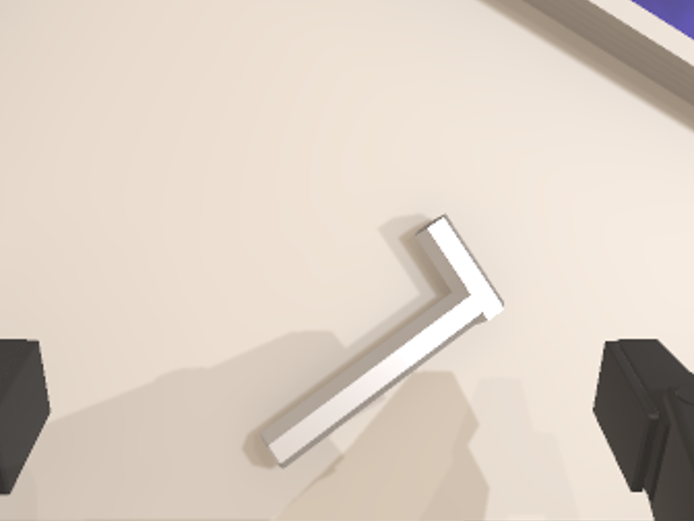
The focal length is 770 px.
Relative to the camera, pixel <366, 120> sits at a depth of 19 centimetres.
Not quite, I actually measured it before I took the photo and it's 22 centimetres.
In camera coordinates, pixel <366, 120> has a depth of 22 centimetres.
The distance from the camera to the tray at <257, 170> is 21.3 centimetres.
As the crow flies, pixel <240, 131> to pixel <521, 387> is 10.8 centimetres.
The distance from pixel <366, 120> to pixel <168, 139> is 5.6 centimetres.
